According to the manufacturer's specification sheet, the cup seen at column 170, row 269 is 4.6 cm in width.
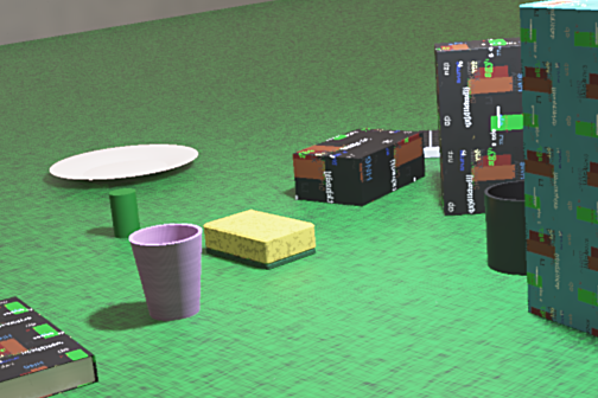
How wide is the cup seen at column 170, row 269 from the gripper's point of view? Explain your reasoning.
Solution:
Physical size ≈ 4.6 cm, as given
So the width is 4.6 cm.
